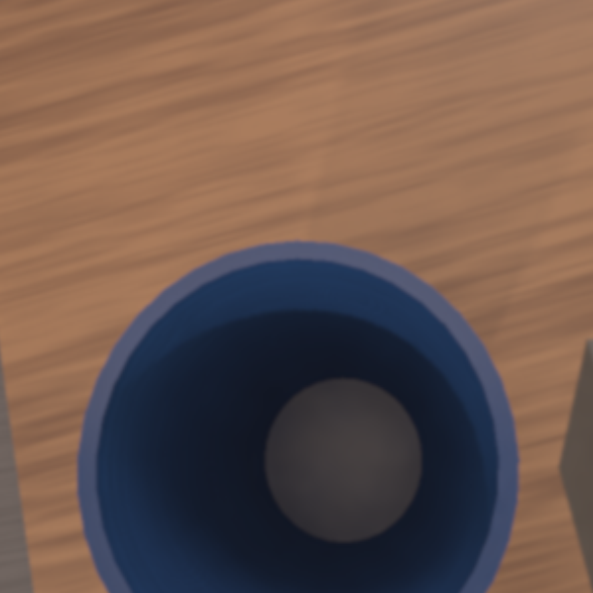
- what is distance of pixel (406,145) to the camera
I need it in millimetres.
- About 254 mm.
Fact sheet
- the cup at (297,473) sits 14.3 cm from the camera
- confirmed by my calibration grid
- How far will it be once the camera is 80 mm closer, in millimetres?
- 63 mm.
